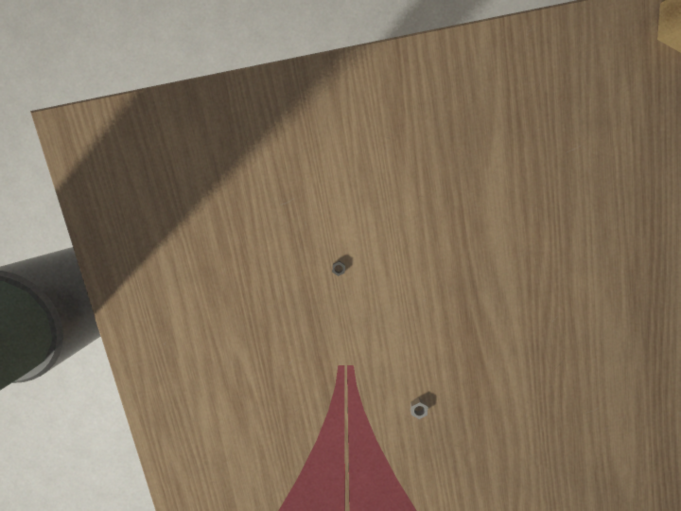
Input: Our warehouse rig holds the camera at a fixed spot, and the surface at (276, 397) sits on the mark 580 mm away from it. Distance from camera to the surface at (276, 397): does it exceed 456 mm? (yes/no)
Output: yes
